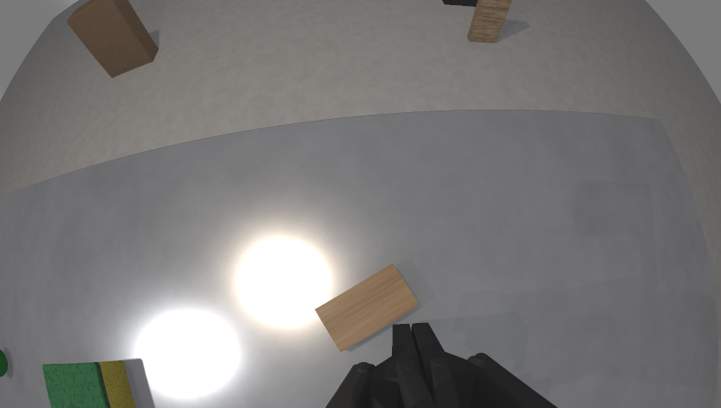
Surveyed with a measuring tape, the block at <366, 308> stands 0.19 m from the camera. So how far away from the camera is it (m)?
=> 0.19 m
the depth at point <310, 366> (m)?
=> 0.193 m
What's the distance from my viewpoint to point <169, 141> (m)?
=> 1.376 m
